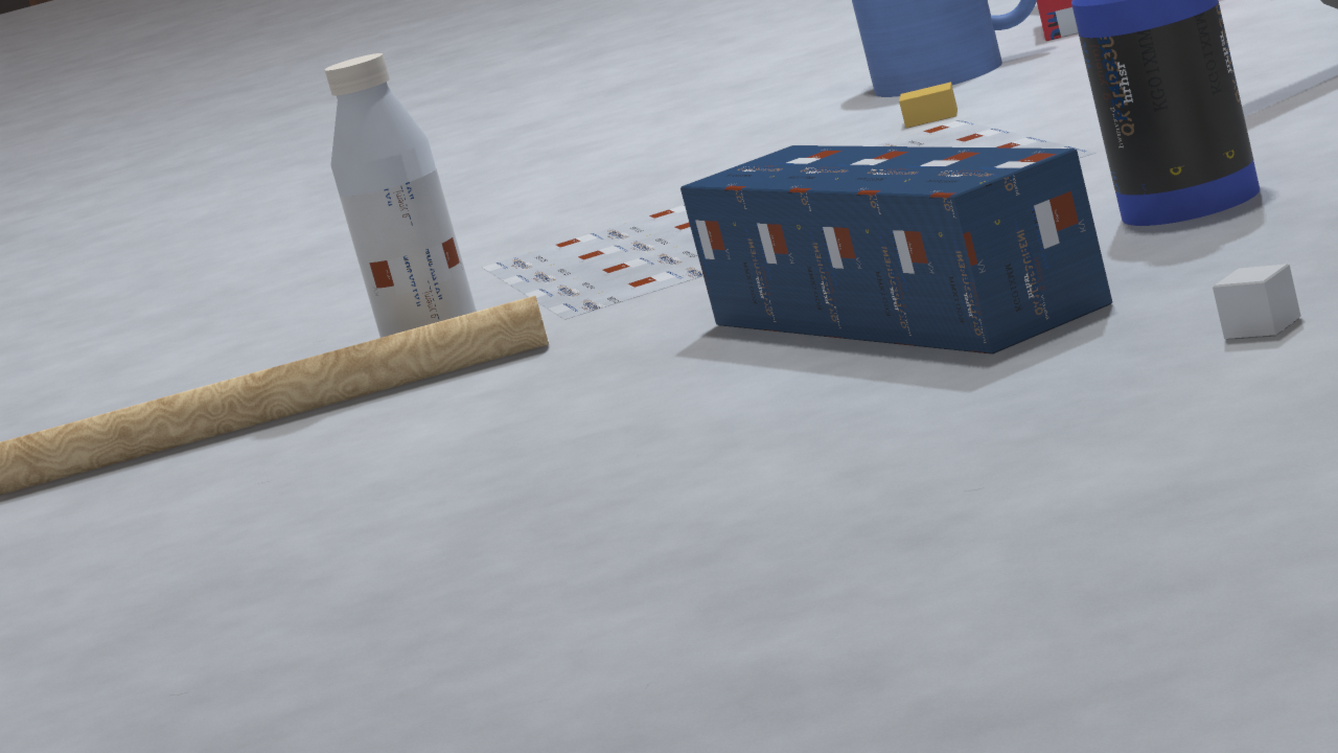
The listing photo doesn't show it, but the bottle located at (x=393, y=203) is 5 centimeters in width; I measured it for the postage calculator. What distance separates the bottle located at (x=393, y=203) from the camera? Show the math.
Real size ≈ 5.0 cm (your figure)
Endpoints: (342, 205), (438, 178)
Size in pixels = √((438 − 342)² + (205 − 178)²) = 100 px
Focal length ≈ 3220 px
Distance from the camera = focal length × real size / size in pixels = 3220 × 5.0 / 100 = 161.0 cm
